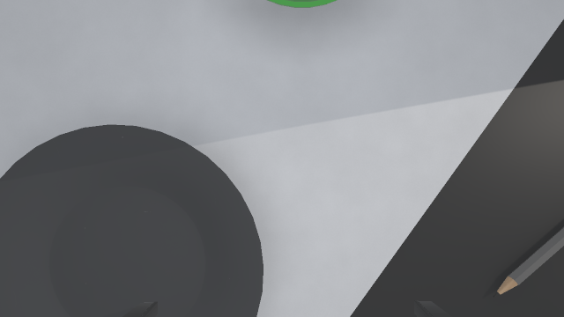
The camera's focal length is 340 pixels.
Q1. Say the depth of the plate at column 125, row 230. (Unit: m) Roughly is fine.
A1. Maybe 0.23 m.

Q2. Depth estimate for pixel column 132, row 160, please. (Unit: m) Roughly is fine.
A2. Maybe 0.23 m.

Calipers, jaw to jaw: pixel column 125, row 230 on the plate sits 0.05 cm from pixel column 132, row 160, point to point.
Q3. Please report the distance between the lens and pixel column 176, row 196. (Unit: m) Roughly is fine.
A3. About 0.23 m.

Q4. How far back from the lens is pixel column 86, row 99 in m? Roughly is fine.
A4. Estimated at 0.24 m.

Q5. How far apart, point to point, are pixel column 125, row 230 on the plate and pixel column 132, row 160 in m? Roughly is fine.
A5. About 0.05 m, going by the photo. Is 0.05 cm a typo?

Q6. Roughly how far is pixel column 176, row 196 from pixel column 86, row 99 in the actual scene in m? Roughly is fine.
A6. Around 0.09 m.

